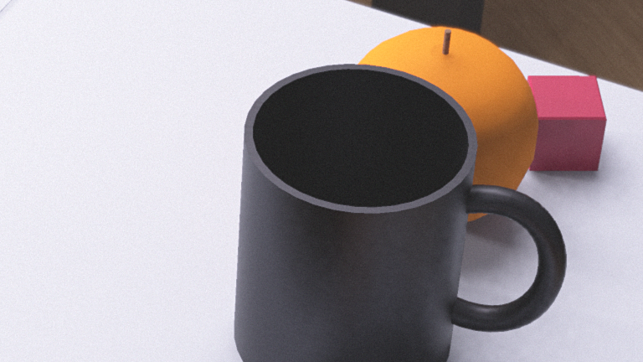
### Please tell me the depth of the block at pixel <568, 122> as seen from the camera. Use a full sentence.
The block at pixel <568, 122> is at a depth of 96.1 centimetres.

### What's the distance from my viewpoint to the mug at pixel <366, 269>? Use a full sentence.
Along the camera's viewing axis, the mug at pixel <366, 269> is 82.5 centimetres out.

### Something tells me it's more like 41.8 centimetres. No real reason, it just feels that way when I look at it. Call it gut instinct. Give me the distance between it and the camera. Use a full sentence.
The mug at pixel <366, 269> sits 82.5 centimetres from the camera.

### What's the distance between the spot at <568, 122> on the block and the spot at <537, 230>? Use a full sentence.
A straight line from the spot at <568, 122> on the block to the spot at <537, 230> would be 13 centimetres long.

